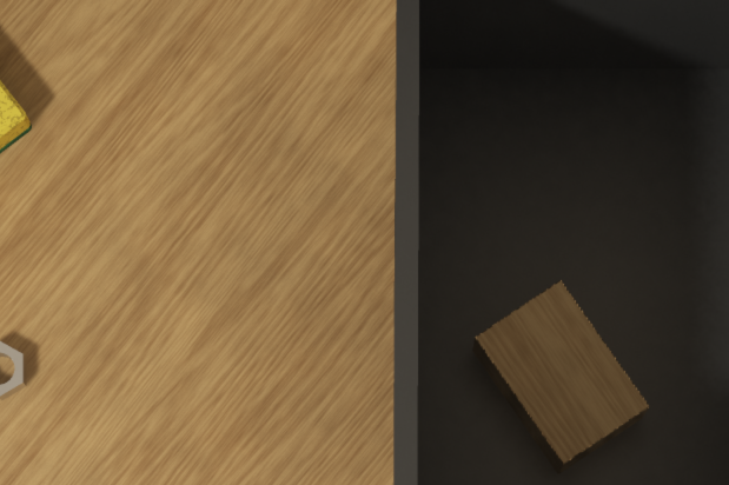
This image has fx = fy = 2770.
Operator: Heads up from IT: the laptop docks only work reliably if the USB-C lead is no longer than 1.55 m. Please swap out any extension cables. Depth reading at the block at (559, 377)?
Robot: The camera is 1.37 m from the block at (559, 377).
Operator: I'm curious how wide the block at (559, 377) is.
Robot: 0.06 m
